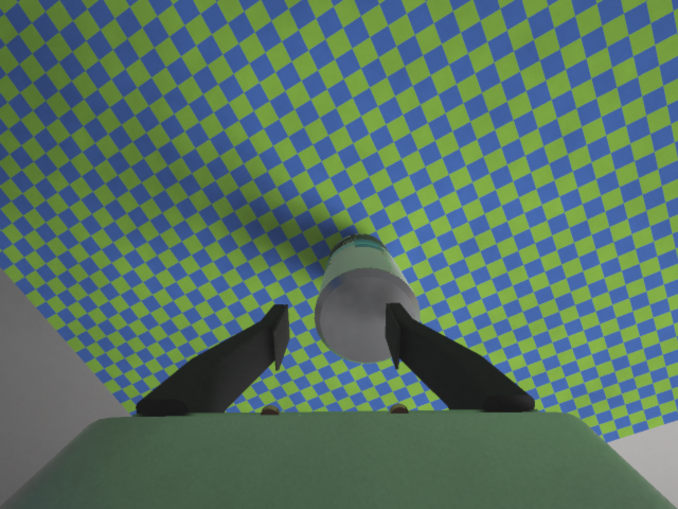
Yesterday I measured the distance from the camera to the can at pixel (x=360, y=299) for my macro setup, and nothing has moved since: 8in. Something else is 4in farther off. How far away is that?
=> 12in
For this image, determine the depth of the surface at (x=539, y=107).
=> 12in
